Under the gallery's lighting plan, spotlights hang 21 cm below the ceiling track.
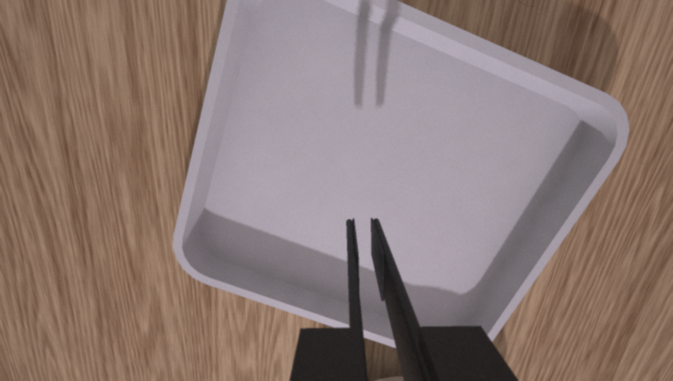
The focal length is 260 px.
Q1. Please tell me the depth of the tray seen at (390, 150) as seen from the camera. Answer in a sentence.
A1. The distance from the camera to the tray seen at (390, 150) is 17.1 cm.

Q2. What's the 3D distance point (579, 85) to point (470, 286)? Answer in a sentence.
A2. The distance from point (579, 85) to point (470, 286) is 14.4 cm.

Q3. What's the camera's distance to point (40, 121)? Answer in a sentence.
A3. The camera sees point (40, 121) at a depth of 17.6 cm.

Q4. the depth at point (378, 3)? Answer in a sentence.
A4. Along the camera's viewing axis, point (378, 3) is 13 cm out.

